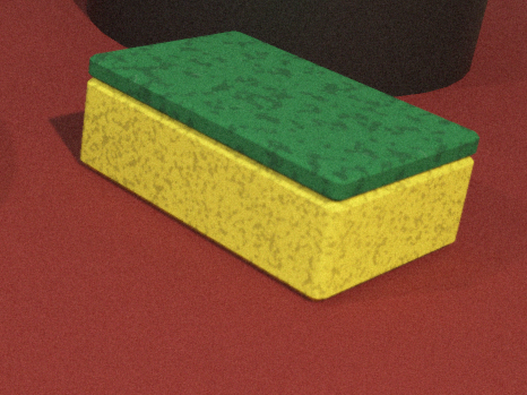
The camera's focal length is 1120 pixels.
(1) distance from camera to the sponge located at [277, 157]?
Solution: 10.4 in
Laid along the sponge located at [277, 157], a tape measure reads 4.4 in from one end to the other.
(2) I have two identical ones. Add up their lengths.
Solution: 8.8 in
